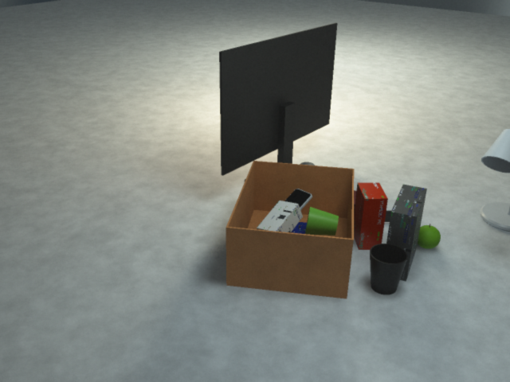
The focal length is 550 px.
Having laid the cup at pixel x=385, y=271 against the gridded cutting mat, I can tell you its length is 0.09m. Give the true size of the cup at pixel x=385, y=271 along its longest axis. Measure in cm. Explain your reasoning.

Real span = 9.0 cm, as given
There's nothing to calculate: the length is 9.0 cm.
